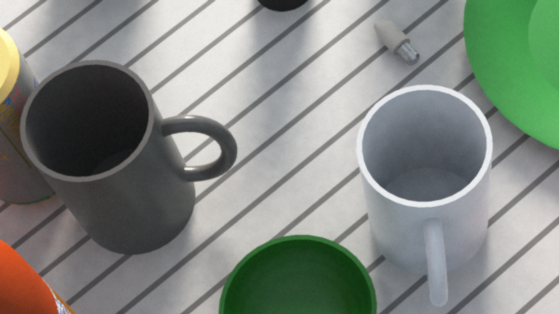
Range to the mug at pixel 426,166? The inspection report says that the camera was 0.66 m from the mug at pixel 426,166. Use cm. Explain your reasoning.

Distance from the camera ≈ 66.0 cm (as stated)
No estimate is needed, so the answer is 66.0 cm.
